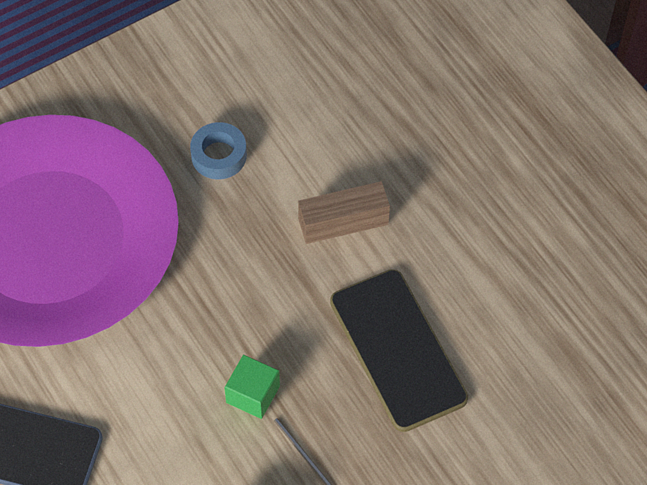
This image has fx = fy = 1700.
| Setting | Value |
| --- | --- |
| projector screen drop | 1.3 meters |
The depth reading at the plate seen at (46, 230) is 1.62 meters.
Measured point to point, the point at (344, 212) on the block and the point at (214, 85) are 0.22 meters apart.
